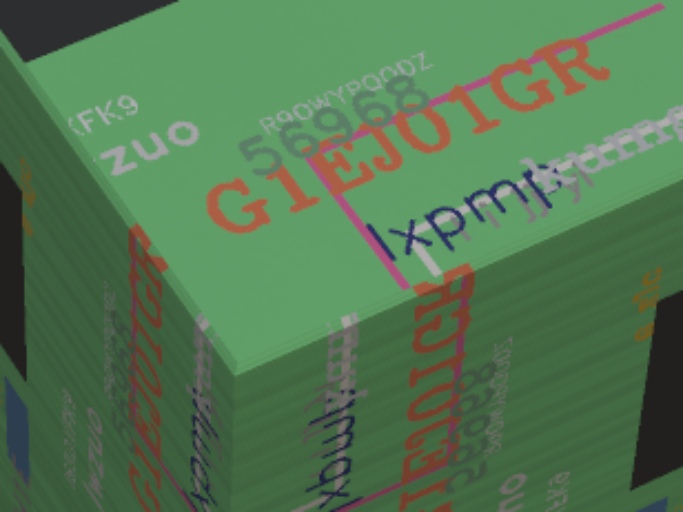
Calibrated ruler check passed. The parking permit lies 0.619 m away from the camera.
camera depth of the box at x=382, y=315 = 0.476 m.
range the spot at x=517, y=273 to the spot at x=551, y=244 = 0.005 m.
